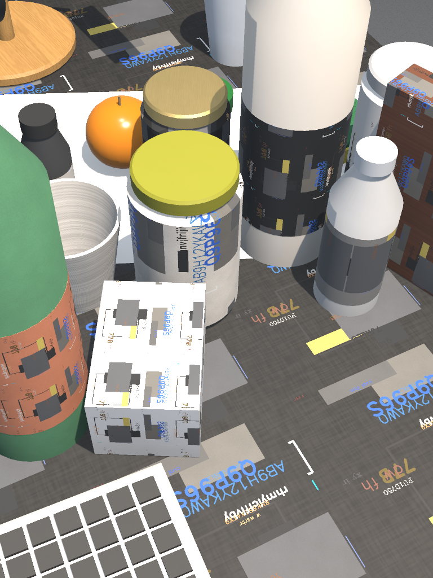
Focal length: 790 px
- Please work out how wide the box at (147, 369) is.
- 7.9 cm
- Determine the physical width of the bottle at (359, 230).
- 5.5 cm
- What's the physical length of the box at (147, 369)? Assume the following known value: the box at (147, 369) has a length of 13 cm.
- 13 cm
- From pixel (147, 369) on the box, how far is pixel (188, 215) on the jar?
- 11.3 cm
